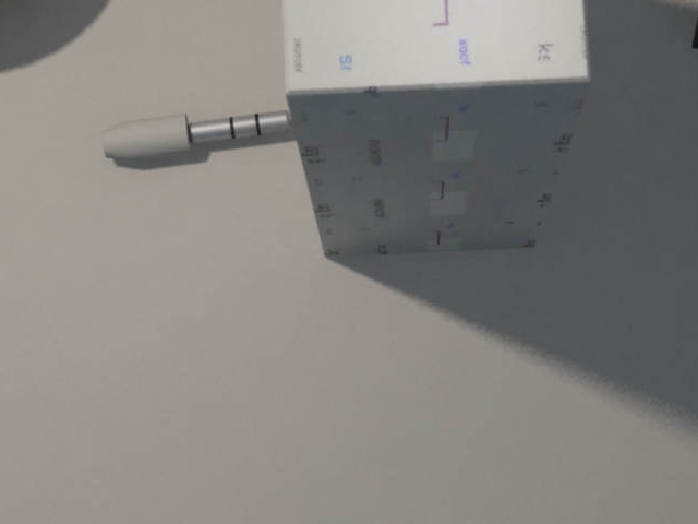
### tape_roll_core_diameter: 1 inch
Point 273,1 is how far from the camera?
Depth: 20.9 inches.

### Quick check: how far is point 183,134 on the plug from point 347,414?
My estimate is 3.7 inches.

